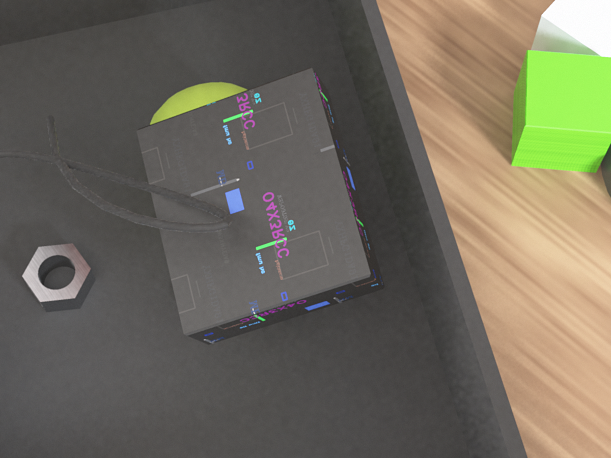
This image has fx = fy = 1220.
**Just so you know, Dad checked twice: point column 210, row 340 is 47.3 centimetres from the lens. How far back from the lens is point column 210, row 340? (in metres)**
0.473m

